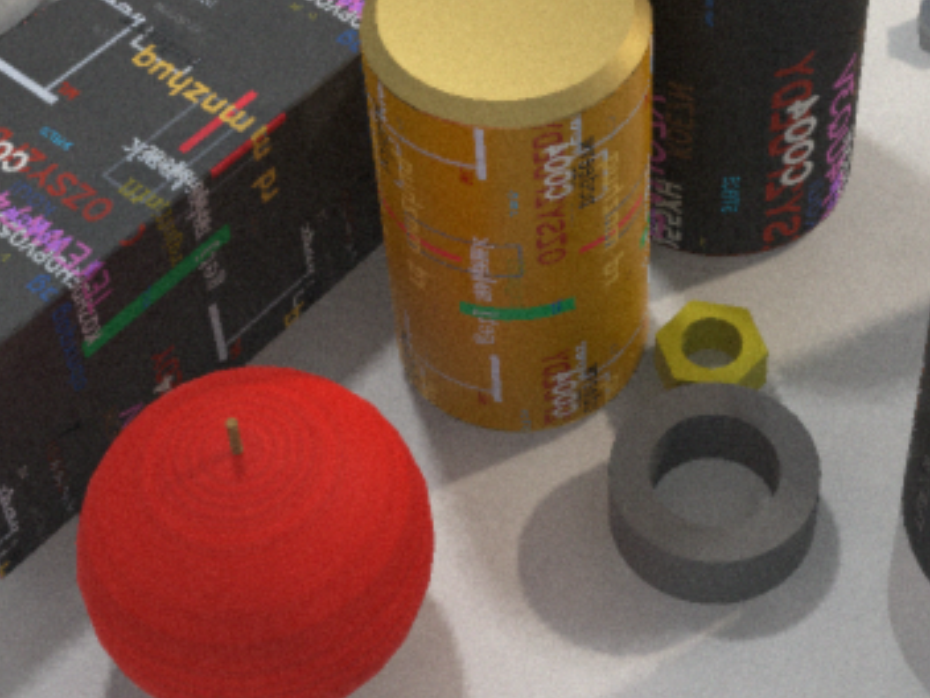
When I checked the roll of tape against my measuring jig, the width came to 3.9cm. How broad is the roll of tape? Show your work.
Real size = 3.9 cm (your figure)
Answer: 3.9 cm
